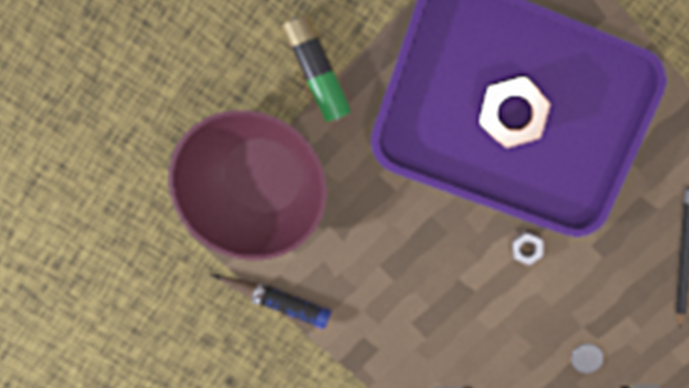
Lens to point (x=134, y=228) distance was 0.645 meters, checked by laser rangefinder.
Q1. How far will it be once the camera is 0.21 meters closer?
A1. 0.435 meters

